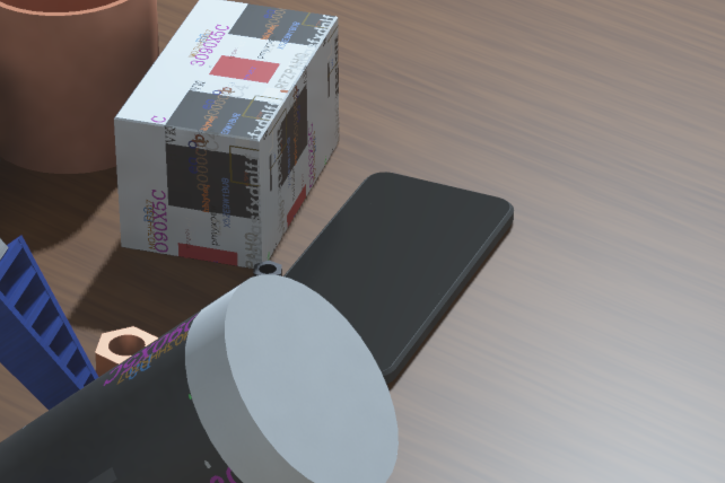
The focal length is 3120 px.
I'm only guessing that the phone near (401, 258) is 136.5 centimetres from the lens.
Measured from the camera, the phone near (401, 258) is 145 centimetres away.
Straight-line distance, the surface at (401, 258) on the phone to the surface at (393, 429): 60.1 centimetres.
